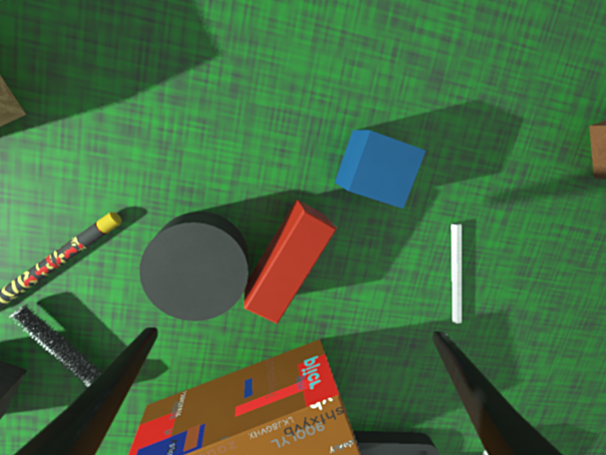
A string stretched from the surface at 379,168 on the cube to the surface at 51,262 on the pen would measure 170 mm.
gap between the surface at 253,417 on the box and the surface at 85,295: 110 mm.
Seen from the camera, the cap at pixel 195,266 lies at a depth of 175 mm.
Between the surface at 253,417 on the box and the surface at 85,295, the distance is 110 mm.
